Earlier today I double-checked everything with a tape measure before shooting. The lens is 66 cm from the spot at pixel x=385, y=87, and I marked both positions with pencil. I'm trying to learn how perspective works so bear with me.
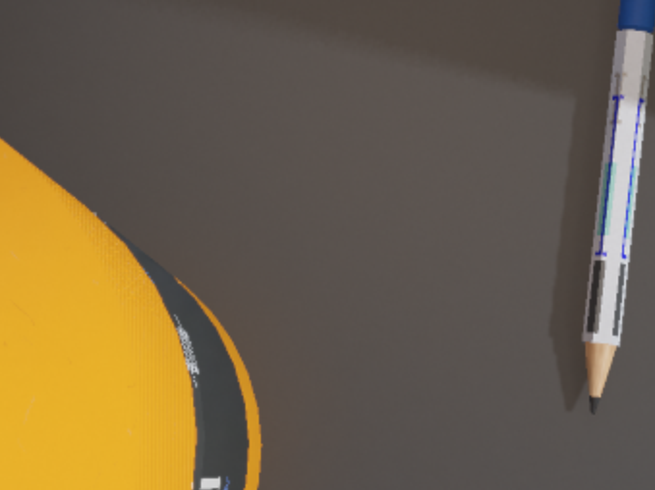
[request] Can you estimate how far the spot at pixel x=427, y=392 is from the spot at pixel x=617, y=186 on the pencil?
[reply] about 7 cm
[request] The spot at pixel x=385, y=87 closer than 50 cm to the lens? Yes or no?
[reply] no
